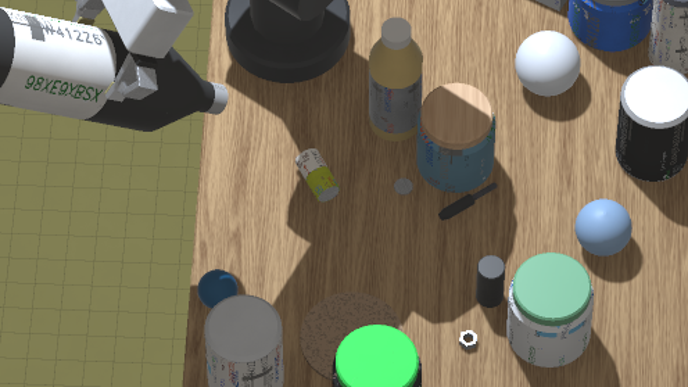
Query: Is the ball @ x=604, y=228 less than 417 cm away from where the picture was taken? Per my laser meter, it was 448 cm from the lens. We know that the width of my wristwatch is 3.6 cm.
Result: No
